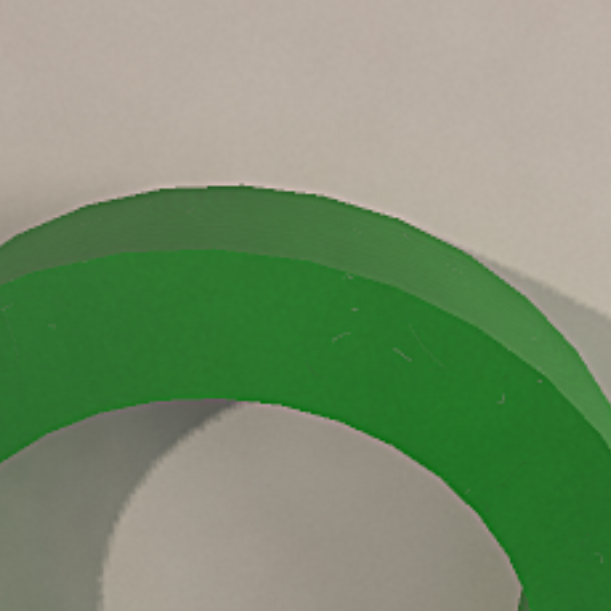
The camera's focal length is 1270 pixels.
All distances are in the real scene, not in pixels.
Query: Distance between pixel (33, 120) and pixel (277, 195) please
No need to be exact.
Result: Just about 3 cm.
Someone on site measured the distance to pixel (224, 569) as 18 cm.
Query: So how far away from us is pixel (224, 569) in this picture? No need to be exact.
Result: The camera is 18 cm from pixel (224, 569).
